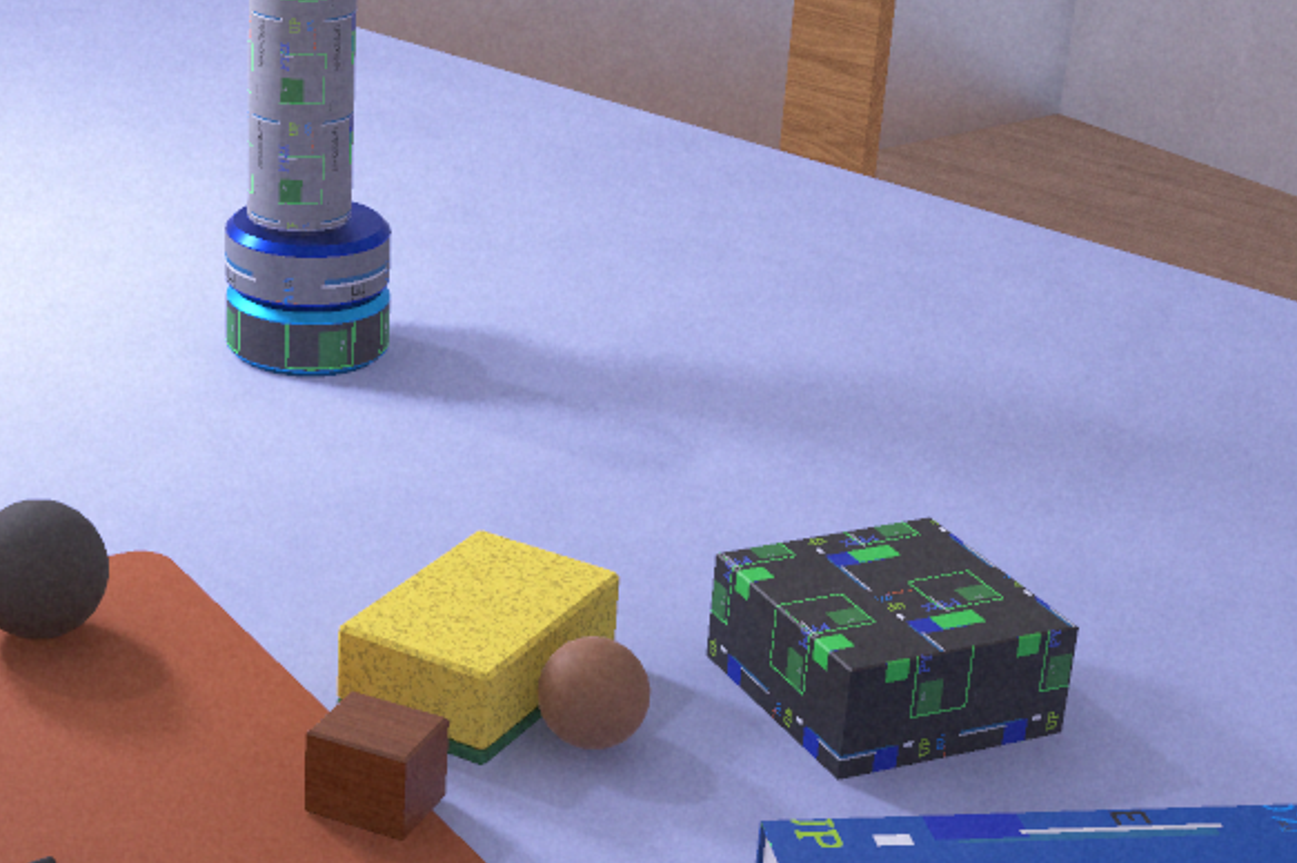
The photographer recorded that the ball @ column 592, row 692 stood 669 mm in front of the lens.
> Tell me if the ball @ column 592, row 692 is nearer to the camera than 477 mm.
no
